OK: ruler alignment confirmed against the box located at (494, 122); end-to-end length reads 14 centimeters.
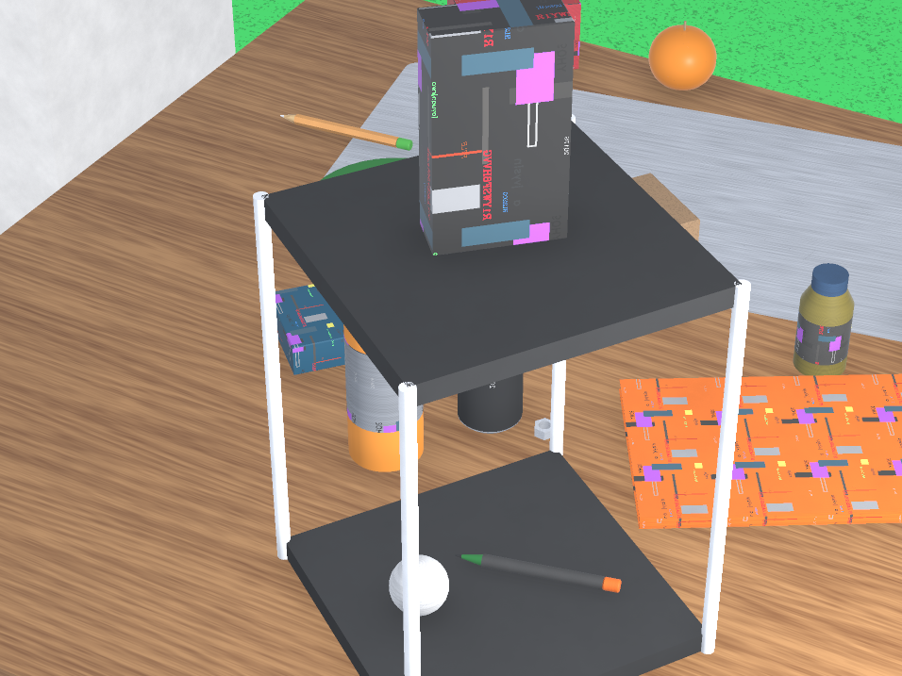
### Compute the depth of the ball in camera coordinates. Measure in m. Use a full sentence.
The distance between the lens and the ball is 1.24 metres.

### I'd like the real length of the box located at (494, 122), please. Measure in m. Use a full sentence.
Along its longest axis, the box located at (494, 122) measures 0.14 metres.

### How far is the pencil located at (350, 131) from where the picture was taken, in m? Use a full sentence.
The pencil located at (350, 131) has a depth from the camera of 1.74 metres.

